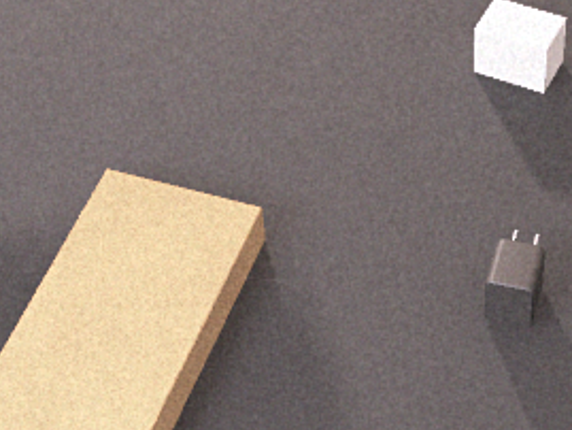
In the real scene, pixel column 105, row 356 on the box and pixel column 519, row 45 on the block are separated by 345 millimetres, point to point.
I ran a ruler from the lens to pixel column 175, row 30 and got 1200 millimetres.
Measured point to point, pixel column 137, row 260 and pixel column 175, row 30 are 230 millimetres apart.
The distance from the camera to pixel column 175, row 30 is 1200 millimetres.
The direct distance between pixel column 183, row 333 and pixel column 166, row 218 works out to 87 millimetres.
